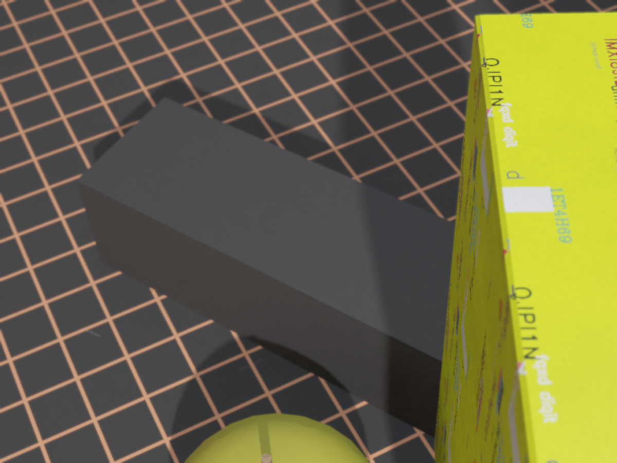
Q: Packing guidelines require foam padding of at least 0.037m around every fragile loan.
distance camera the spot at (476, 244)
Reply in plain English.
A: I'd estimate 0.195m.
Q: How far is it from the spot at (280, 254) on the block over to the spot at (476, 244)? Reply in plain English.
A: Roughly 0.129m in a straight line.
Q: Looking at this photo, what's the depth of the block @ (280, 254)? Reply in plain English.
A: 0.317m.
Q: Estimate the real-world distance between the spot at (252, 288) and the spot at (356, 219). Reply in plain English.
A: That's roughly 0.039m.
